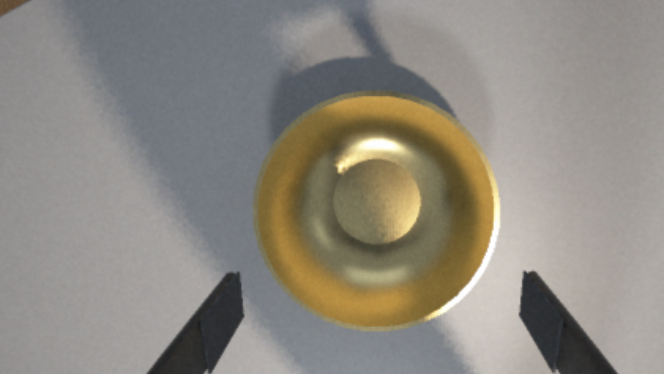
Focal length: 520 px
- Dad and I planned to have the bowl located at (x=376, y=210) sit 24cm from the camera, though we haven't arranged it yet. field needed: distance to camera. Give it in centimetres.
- 32.5cm from the camera.
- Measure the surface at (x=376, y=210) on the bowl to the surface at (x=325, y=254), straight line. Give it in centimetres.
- approx 4.3cm
